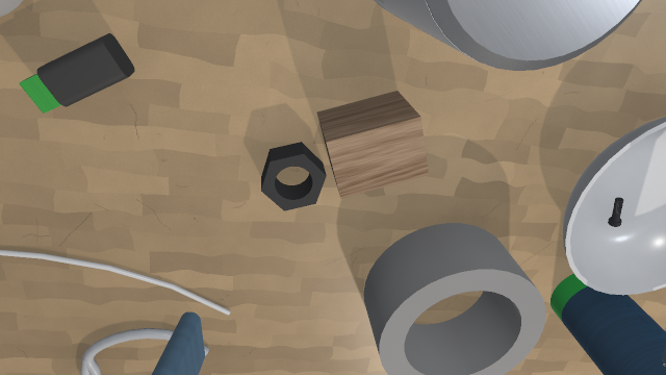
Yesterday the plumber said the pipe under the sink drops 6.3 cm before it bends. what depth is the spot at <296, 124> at 24.6 cm.
